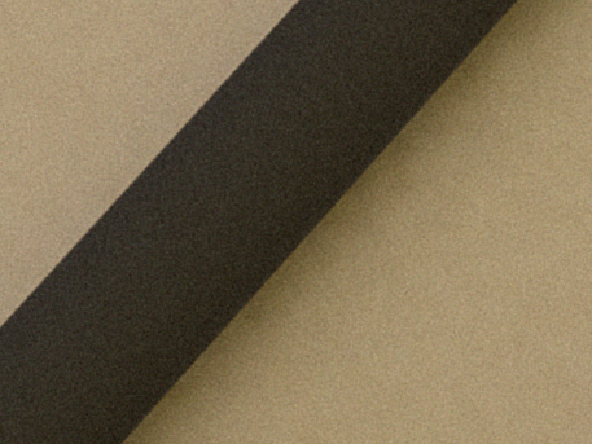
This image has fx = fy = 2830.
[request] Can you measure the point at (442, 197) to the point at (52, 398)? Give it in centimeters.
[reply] about 6.9 cm
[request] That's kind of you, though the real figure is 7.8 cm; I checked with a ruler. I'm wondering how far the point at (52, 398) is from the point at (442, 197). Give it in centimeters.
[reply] 7.8 cm
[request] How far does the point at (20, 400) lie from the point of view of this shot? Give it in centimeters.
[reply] about 45.4 cm
